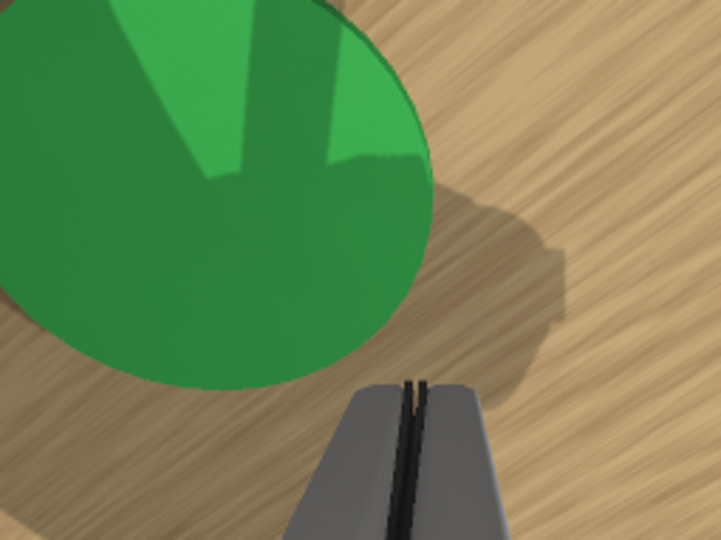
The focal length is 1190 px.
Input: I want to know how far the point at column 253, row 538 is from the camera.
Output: about 29.4 cm
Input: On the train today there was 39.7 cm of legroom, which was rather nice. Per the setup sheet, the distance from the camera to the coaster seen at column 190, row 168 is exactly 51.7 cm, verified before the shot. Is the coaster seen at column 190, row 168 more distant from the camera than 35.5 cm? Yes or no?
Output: yes
